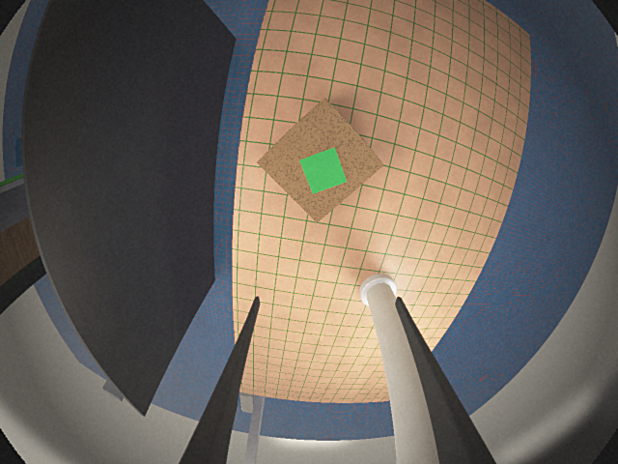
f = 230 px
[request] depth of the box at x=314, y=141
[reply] 0.338m
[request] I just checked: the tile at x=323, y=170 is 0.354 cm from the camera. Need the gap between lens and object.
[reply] 0.354 cm can't be right. It looks like about 0.354m.
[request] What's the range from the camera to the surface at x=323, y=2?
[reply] 0.279m
